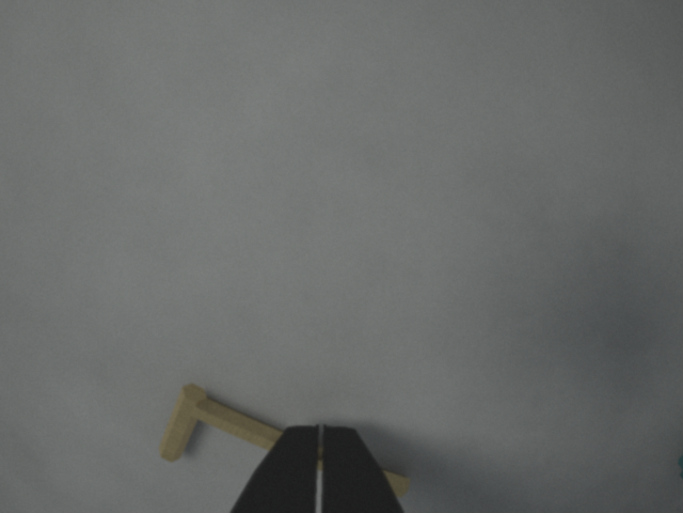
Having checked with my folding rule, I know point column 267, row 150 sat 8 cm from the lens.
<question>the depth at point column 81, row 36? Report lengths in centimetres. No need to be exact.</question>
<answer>7 cm from the camera.</answer>
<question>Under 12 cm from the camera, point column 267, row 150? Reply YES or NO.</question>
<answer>YES.</answer>
